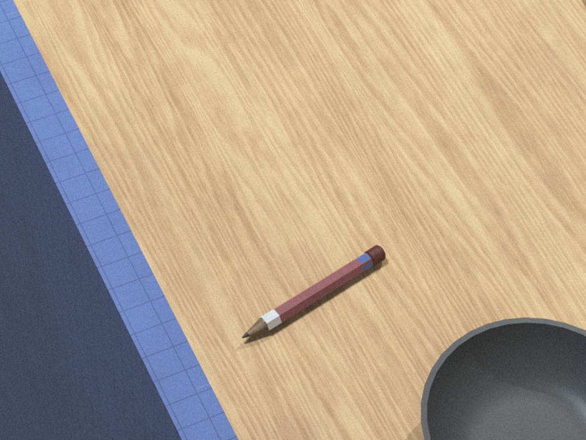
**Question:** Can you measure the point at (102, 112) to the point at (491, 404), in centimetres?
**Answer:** 26.6

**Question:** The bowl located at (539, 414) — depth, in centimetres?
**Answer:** 83.9

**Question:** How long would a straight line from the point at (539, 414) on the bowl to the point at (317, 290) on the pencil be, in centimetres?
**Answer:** 12.6

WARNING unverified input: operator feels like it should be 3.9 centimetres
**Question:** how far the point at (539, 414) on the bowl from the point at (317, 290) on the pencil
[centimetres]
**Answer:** 12.6

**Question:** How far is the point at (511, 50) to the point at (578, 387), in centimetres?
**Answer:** 22.4

